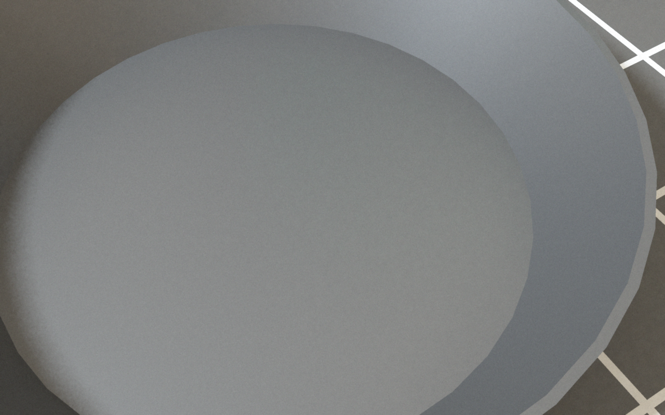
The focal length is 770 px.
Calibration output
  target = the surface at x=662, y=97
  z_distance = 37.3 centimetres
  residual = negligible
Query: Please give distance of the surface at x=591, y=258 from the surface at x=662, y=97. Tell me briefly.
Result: I get 14 centimetres.
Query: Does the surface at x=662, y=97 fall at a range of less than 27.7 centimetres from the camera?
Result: No.
